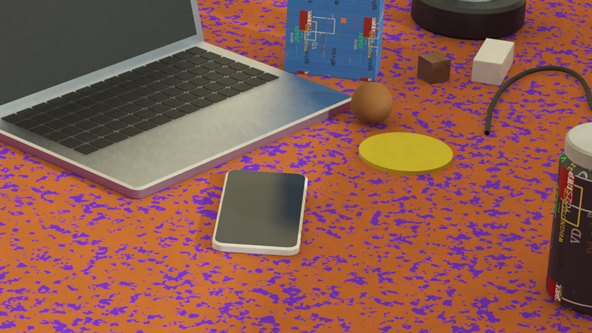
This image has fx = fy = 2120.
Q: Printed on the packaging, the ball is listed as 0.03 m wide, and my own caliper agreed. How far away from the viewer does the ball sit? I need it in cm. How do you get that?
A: True span ≈ 3.0 cm (your figure)
Opposite edges: (351, 103), (392, 103)
Apparent span = 392 − 351 = 41 px
Depth = focal length × true span / apparent span = 2120 × 3.0 / 41 = 155.1 cm
